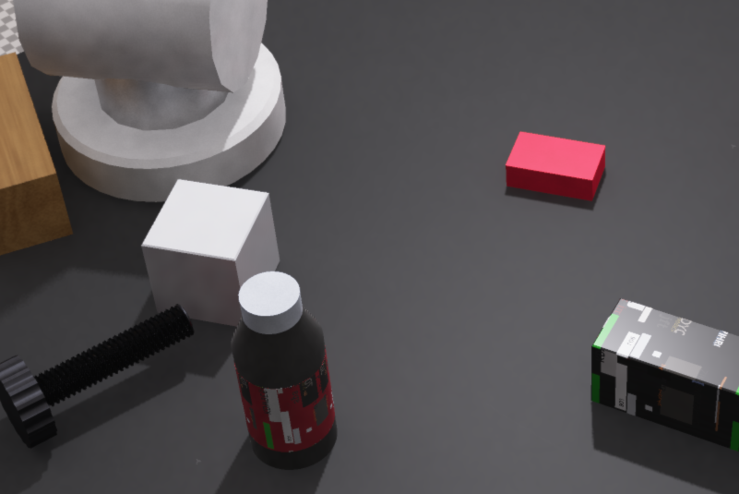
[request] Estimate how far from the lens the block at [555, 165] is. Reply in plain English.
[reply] 104.5 cm, roughly.
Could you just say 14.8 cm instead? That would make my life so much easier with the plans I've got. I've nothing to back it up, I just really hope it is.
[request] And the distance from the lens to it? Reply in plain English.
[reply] 104.5 cm or so.
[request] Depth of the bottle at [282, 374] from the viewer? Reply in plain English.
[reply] It's about 86.7 cm away.
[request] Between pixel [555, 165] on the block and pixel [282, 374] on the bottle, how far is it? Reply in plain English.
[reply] The distance is about 26 cm.
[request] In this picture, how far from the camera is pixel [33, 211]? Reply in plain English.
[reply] It's roughly 104 cm from the lens.
